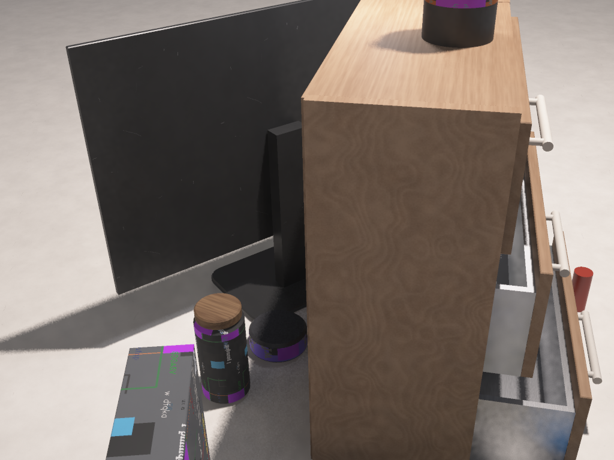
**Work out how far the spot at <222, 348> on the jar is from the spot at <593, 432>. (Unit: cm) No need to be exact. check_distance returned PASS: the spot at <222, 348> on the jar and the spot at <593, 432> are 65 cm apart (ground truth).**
65 cm

